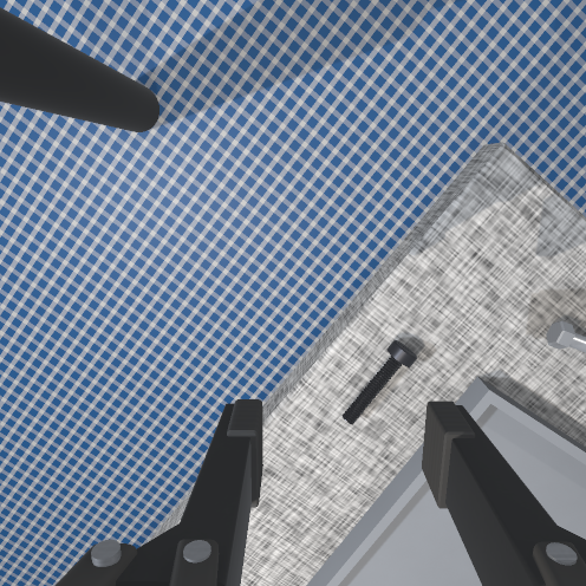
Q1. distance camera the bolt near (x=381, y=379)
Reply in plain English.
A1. In camera coordinates, the bolt near (x=381, y=379) has a depth of 26 centimetres.

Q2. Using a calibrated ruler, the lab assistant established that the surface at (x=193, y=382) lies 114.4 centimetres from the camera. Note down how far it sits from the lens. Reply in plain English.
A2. Relative to the camera, the surface at (x=193, y=382) sits at a depth of 114.4 centimetres.

